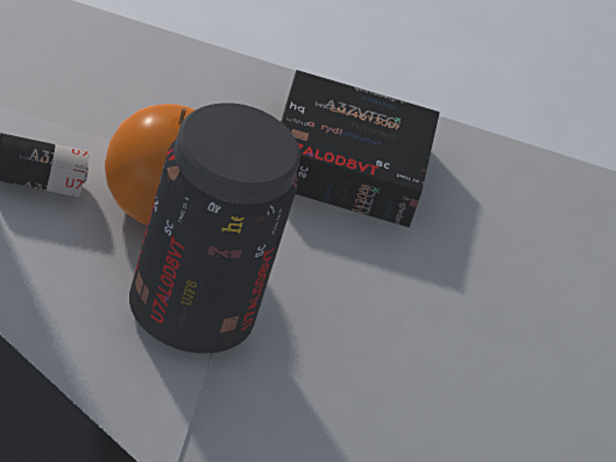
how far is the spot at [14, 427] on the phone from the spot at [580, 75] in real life approx. 1.45 m
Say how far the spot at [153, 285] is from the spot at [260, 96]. approx. 0.23 m
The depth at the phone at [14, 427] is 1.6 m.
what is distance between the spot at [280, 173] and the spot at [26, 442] approx. 0.19 m
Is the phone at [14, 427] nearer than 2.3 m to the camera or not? yes
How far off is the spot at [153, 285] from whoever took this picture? approx. 1.66 m
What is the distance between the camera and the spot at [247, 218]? approx. 1.61 m
